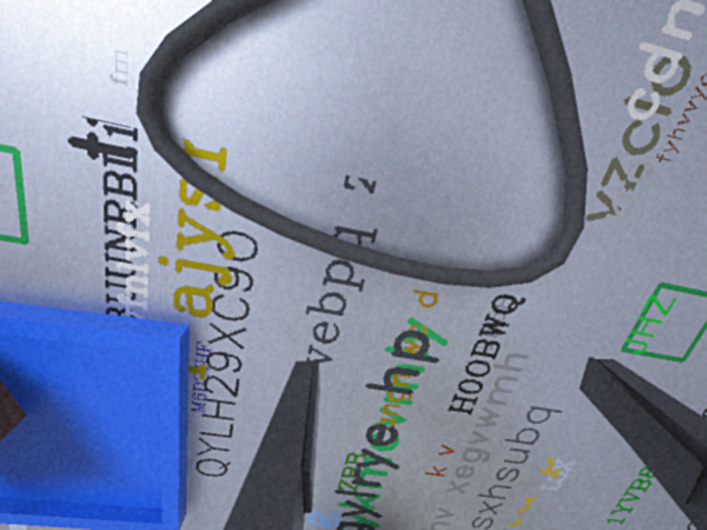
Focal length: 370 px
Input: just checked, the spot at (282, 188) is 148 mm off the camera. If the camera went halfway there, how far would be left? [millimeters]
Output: 74 mm
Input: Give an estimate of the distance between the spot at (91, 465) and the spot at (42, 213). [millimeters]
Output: 135 mm
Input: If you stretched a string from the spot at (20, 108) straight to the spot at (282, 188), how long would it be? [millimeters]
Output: 97 mm
